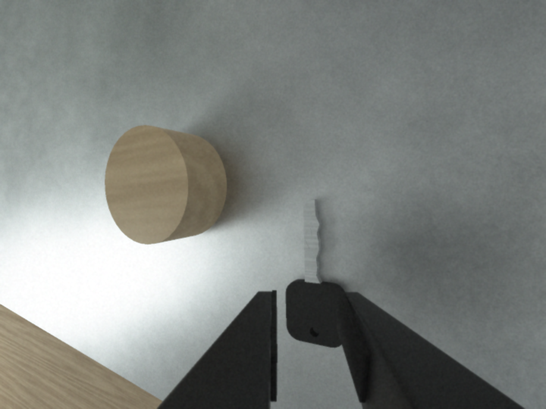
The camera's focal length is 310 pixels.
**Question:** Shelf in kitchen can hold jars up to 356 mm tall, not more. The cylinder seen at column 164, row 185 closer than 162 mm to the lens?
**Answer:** yes

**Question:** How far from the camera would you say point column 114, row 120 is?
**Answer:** roughly 180 mm

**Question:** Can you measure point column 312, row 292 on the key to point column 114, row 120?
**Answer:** roughly 146 mm

